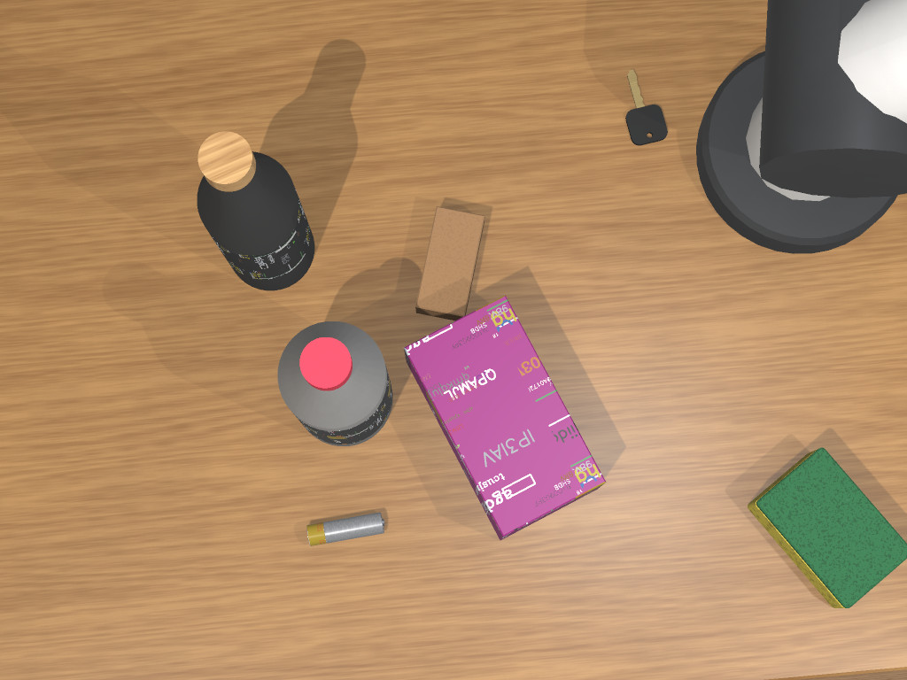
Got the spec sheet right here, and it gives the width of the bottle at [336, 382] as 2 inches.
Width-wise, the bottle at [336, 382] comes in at 2 inches.
